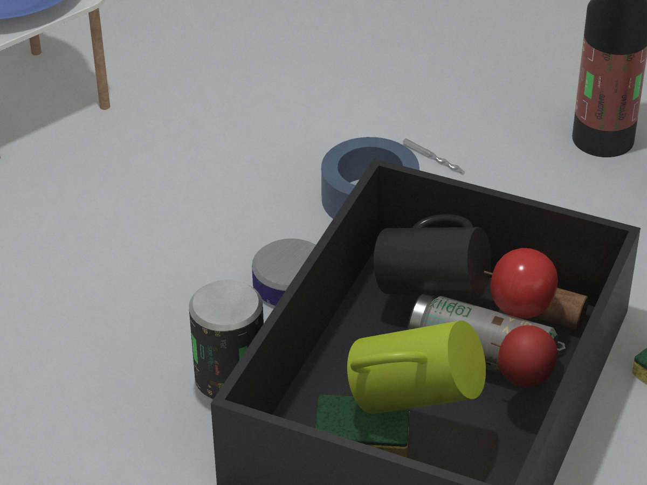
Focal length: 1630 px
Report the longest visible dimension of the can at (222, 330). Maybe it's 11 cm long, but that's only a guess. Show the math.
Distance from the camera ~ 165.6 cm
Opposite edges: (193, 361), (245, 283)
Size in the image = sqrt((245 - 193)**2 + (361 - 283)**2) = 94 px
Physical size = distance from the camera * size in the image / focal length = 165.6 * 94 / 1630 = 9.5 cm
